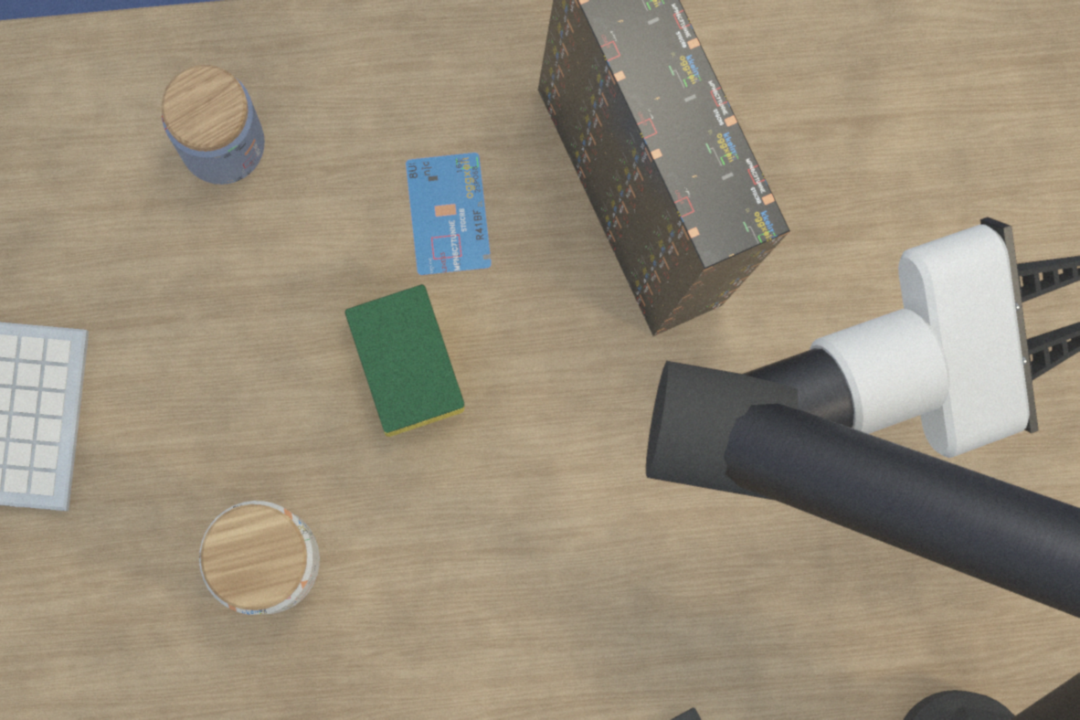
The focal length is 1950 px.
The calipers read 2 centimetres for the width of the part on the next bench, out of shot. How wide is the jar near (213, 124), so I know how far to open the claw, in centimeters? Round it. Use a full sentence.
Width-wise, the jar near (213, 124) comes in at 6 centimetres.
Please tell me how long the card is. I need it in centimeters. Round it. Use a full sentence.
The true length of the card, not its pixel size, is 9 centimetres.
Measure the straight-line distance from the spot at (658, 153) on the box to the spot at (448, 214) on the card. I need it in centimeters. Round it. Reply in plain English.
Straight-line distance, the spot at (658, 153) on the box to the spot at (448, 214) on the card: 31 centimetres.
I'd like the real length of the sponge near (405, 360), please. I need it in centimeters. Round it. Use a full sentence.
The span of the sponge near (405, 360) along its longest direction is 9 centimetres.
